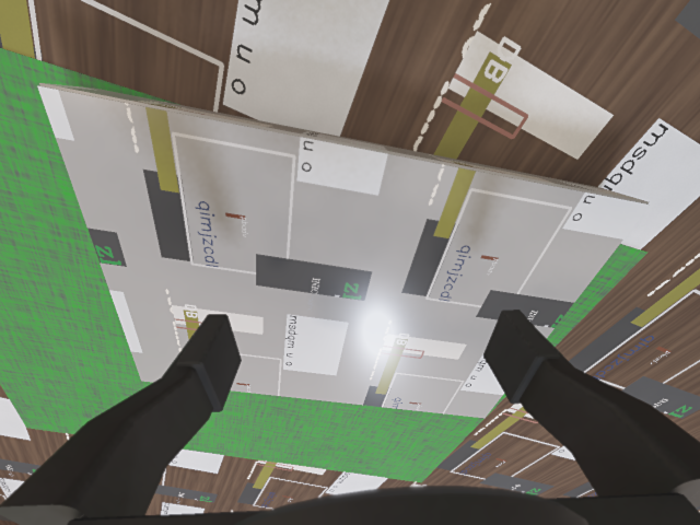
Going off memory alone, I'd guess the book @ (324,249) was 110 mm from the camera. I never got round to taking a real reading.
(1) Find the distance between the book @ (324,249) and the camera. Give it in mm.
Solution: about 125 mm
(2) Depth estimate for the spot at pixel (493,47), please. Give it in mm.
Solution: about 107 mm
